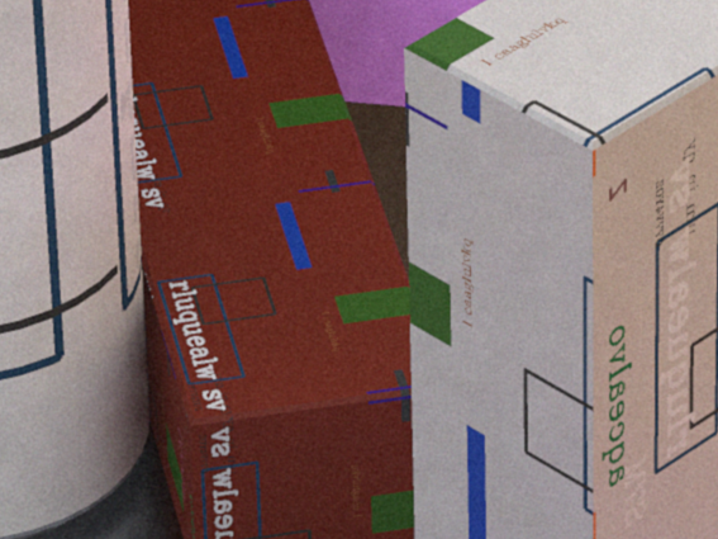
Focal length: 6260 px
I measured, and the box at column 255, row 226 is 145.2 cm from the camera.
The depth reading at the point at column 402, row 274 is 143.5 cm.
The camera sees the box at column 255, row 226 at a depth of 145.2 cm.
